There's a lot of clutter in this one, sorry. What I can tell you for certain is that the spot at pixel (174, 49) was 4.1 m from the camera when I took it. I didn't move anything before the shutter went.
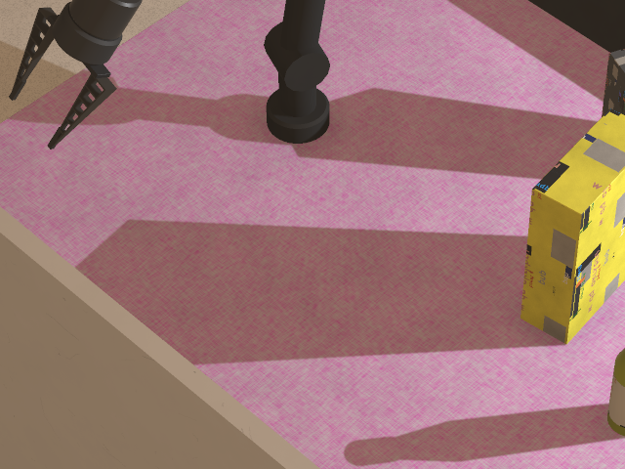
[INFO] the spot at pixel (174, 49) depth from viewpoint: 4.1 m.
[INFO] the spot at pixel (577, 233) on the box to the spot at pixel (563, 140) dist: 0.53 m.
